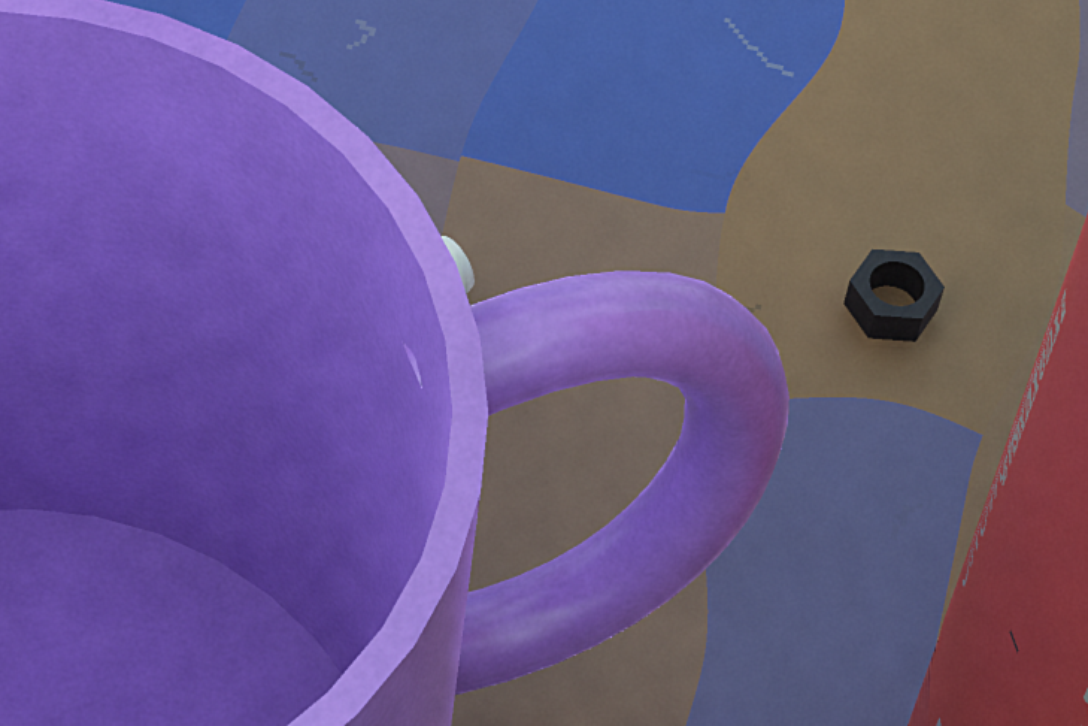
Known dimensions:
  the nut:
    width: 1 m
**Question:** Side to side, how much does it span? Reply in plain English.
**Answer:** About 1 cm, going by the photo. Is 1 m a typo?

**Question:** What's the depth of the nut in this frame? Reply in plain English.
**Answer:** I'd estimate 39.9 cm.

